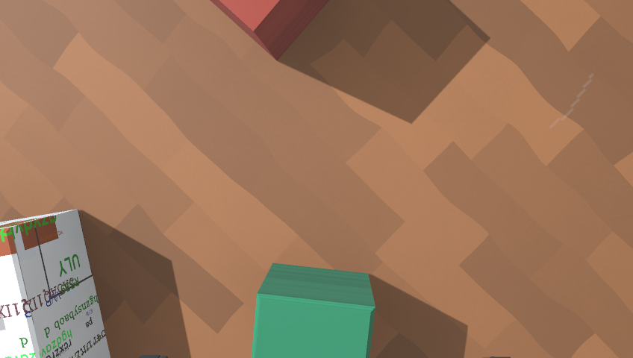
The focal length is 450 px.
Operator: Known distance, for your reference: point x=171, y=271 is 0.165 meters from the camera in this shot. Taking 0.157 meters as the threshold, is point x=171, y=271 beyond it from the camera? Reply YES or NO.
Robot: YES
